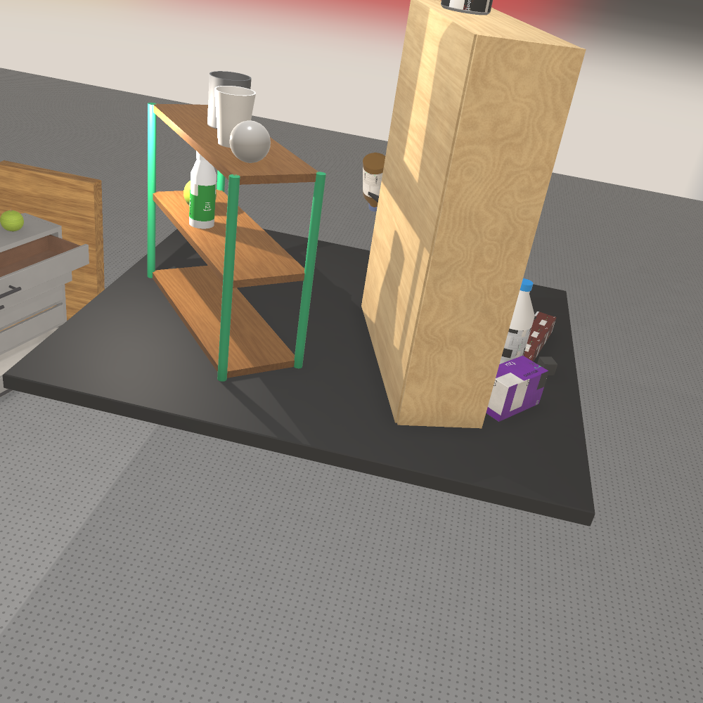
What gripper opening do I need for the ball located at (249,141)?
0.06 m.
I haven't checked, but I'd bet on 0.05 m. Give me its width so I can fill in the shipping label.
0.06 m.
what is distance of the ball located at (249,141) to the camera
1.21 m.
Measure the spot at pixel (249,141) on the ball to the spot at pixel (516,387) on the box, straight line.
0.62 m.
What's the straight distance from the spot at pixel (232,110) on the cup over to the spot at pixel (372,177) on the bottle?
0.61 m.
